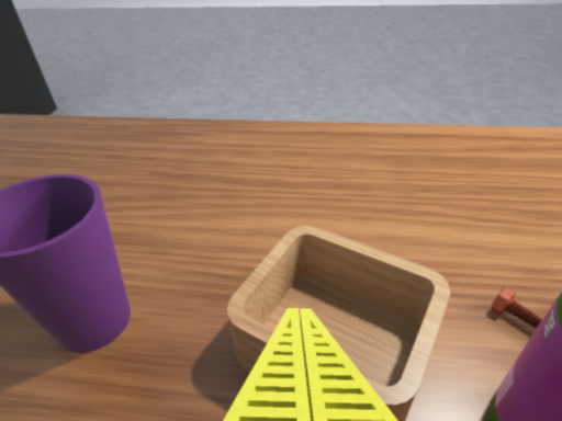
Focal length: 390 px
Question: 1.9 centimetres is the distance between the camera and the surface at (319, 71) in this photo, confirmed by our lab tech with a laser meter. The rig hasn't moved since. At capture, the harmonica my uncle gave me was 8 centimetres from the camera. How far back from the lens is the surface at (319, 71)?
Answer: It looks closer to 260 centimetres, so I'd double-check that 1.9 centimetres.

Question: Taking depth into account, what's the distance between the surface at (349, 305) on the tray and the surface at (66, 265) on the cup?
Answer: 17 centimetres.

